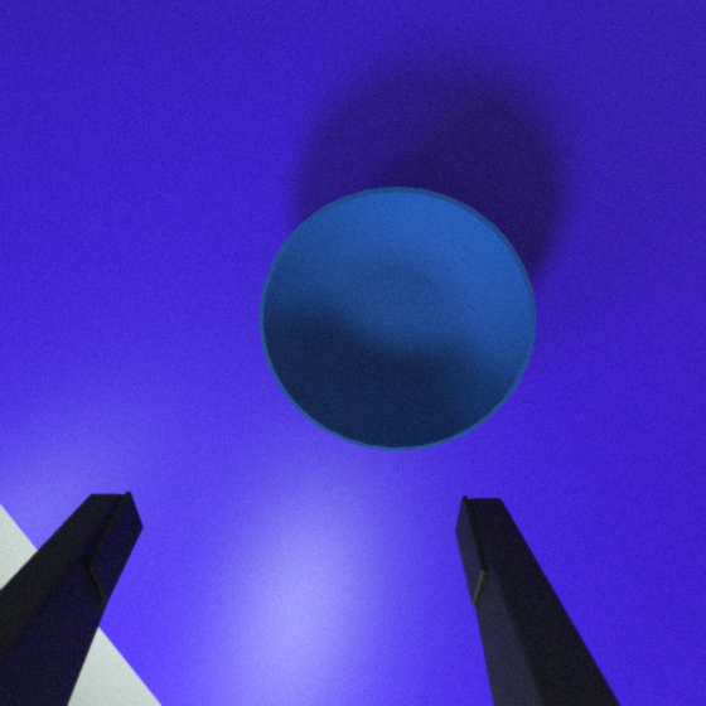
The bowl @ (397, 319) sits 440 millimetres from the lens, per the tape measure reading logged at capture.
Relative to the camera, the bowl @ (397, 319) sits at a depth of 440 millimetres.
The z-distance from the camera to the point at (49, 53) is 399 millimetres.
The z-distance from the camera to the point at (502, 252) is 360 millimetres.
